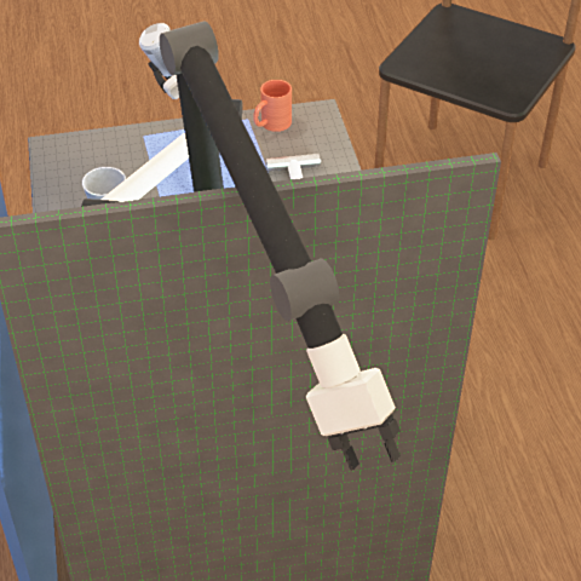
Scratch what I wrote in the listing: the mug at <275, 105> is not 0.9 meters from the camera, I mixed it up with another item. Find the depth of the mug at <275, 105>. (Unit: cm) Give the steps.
True size ≈ 10.7 cm
Edge pixels: (272, 80), (272, 130)
Size in pixels = 130 - 80 = 50 px
Focal length ≈ 1180 px
Depth = focal length × true size / size in pixels = 1180 × 10.7 / 50 = 252.5 cm
